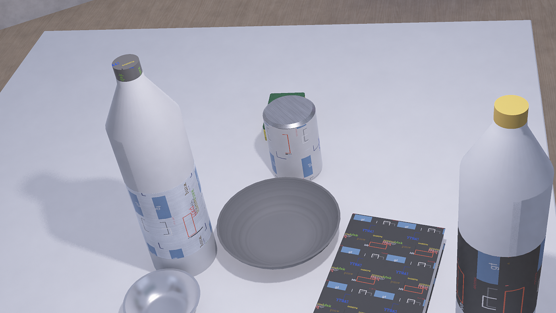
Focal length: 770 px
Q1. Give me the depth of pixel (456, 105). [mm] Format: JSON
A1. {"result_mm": 1205}

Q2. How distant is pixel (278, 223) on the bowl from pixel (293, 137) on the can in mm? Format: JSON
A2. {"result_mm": 118}

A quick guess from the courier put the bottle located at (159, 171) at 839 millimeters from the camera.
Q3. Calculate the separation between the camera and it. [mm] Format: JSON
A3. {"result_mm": 888}

